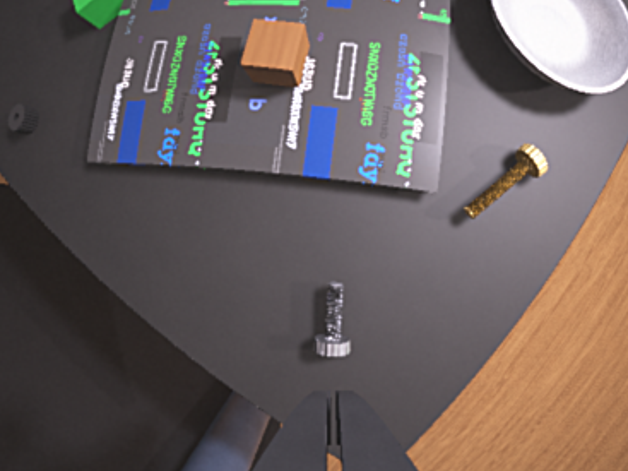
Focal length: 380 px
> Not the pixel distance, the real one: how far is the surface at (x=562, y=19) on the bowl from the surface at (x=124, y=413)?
73.5 centimeters
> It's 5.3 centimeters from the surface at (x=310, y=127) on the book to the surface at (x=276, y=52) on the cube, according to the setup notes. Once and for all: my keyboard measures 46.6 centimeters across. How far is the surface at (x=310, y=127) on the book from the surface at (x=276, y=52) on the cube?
5.3 centimeters
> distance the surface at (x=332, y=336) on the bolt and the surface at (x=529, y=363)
95.9 centimeters
